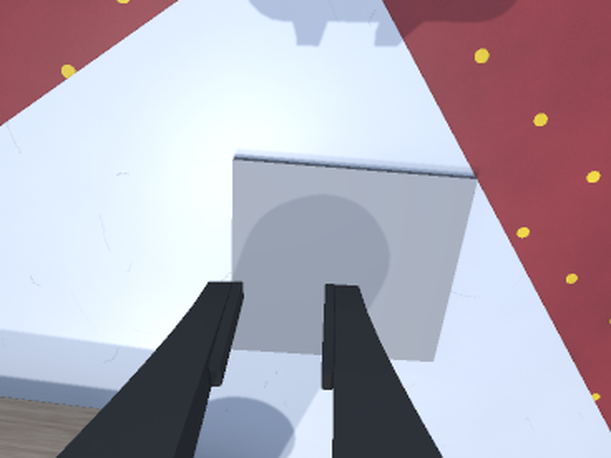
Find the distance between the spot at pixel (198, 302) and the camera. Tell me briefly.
Roughly 10.6 centimeters.

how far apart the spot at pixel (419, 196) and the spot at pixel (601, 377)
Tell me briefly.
It comes to 13.6 centimeters.

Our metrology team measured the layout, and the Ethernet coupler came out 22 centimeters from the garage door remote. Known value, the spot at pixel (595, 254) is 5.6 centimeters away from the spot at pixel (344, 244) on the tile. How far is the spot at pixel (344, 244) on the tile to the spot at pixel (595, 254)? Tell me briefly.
5.6 centimeters

